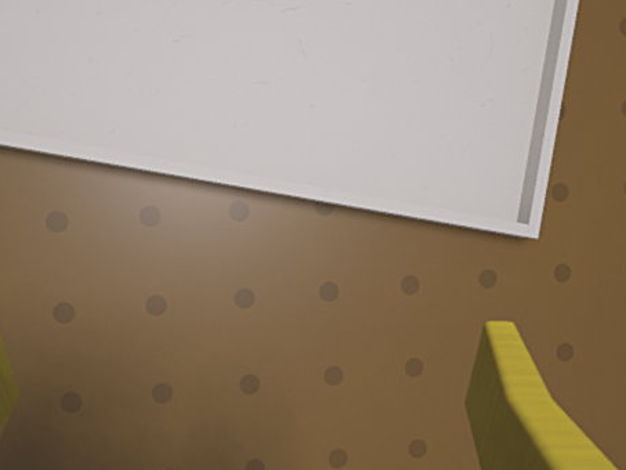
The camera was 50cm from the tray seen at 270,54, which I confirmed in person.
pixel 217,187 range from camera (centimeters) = 50
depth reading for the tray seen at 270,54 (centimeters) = 50
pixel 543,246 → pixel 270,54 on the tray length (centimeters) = 26
